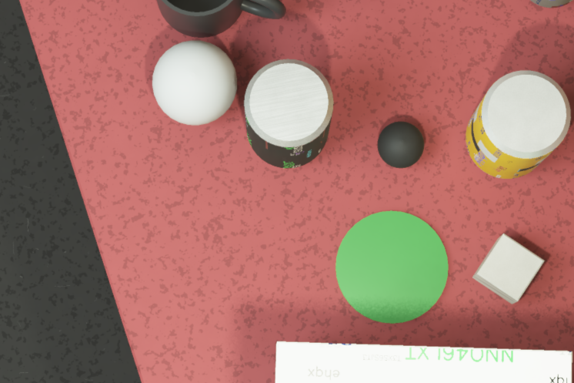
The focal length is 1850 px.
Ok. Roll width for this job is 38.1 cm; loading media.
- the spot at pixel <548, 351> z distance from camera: 117.5 cm
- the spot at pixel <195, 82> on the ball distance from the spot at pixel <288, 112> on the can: 9.6 cm
